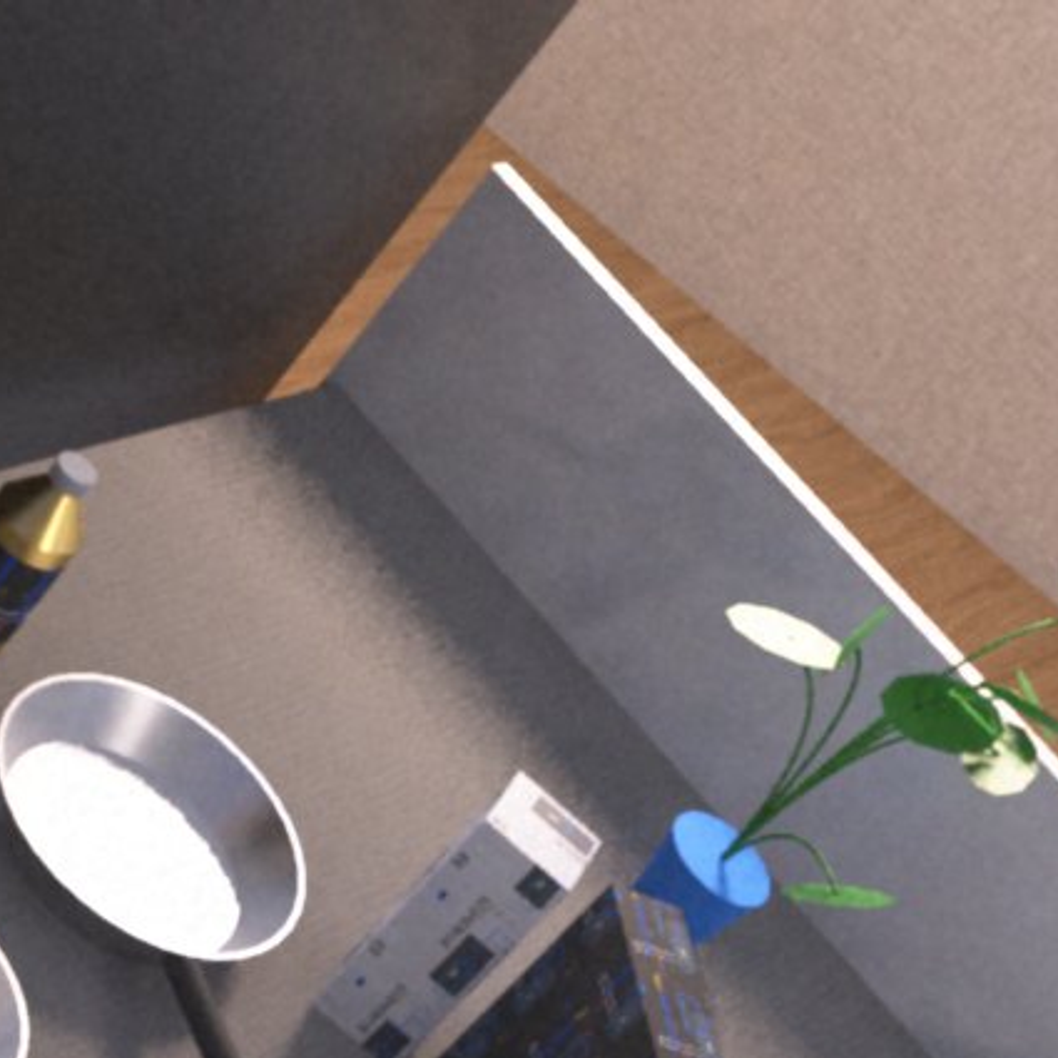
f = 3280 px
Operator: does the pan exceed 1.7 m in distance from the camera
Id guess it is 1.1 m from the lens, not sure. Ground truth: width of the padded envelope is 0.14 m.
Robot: Yes.
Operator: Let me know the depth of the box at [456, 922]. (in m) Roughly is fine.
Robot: 2.2 m.
